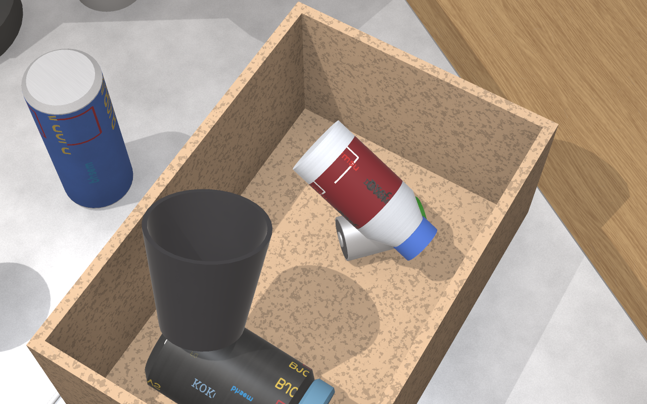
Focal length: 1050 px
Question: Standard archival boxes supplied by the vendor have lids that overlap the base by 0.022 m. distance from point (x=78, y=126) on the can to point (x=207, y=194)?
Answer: Approx. 0.113 m

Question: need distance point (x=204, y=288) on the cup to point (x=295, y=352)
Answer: Approx. 0.154 m

